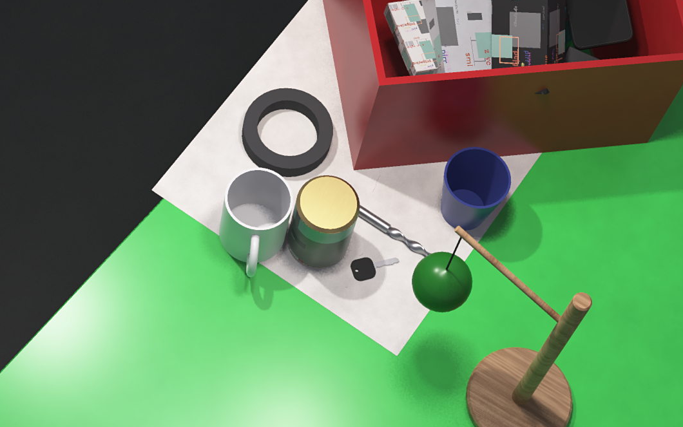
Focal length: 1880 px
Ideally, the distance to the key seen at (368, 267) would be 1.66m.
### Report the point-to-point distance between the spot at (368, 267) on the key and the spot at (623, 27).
Around 0.43m

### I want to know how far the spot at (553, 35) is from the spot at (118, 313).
Around 0.6m

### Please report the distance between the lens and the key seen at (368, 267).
Around 2.25m

